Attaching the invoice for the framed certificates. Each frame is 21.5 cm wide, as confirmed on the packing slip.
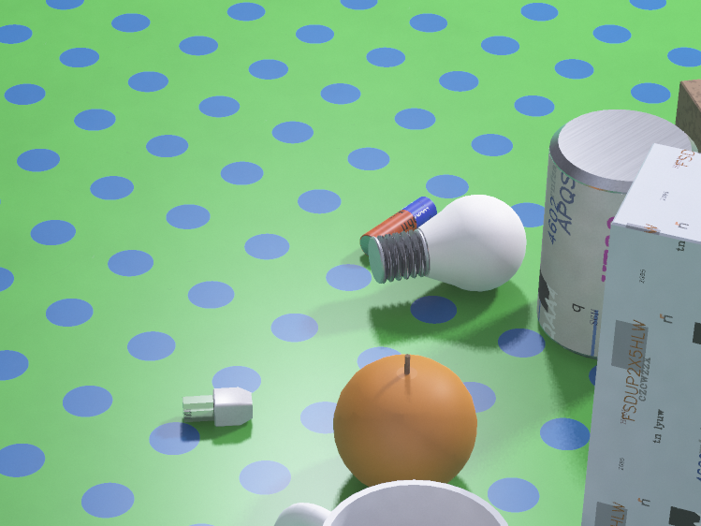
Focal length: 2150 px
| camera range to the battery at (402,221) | 117.1 cm |
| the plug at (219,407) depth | 104.1 cm |
